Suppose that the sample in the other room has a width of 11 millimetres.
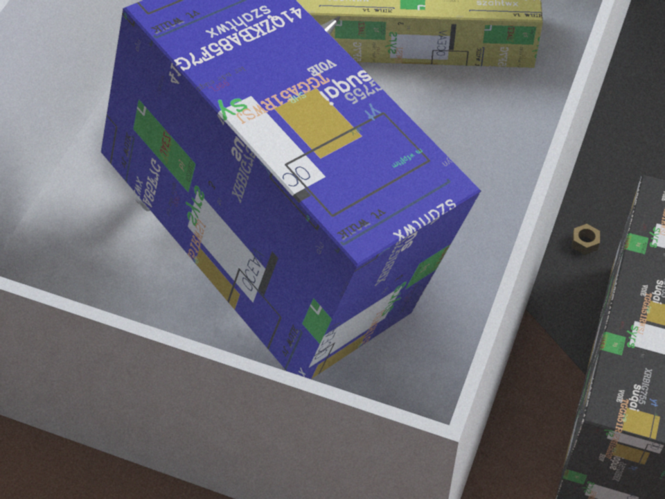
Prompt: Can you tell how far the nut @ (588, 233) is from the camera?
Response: 624 millimetres

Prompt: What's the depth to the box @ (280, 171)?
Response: 456 millimetres

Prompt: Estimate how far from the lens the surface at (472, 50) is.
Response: 681 millimetres

